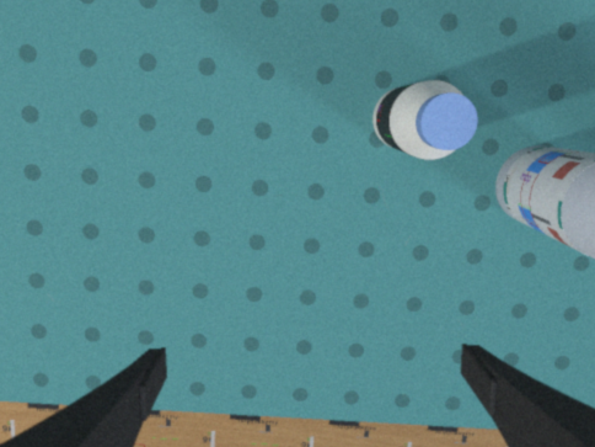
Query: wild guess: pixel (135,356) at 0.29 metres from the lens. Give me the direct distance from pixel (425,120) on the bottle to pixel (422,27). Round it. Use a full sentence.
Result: The distance from pixel (425,120) on the bottle to pixel (422,27) is 0.13 metres.
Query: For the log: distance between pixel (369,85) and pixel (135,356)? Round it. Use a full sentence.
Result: As the crow flies, pixel (369,85) to pixel (135,356) is 0.29 metres.
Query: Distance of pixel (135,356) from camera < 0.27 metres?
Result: Nope
